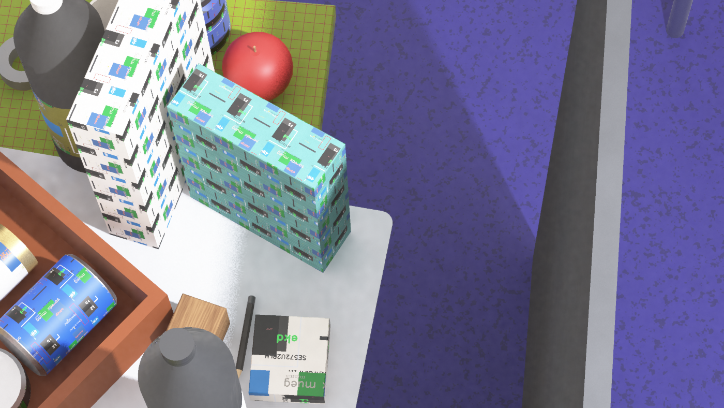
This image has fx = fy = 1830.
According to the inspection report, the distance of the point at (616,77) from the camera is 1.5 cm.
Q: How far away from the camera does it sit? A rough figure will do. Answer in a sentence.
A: I think there's been a mix-up: it looks like 1.5 m, not 1.5 cm.
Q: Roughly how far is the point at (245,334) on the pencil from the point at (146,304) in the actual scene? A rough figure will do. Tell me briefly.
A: 0.1 m or so.
